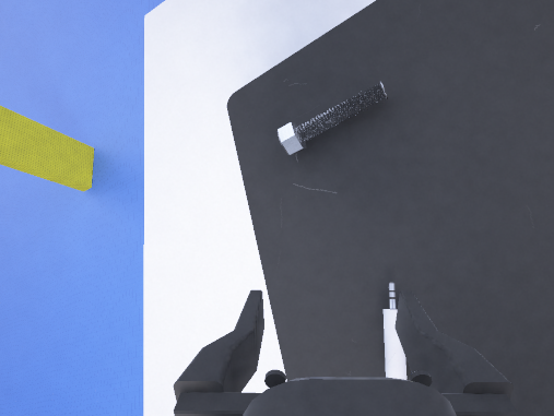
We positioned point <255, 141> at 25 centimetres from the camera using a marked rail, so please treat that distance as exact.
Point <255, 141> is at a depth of 25 centimetres.
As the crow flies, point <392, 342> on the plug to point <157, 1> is 219.4 centimetres.
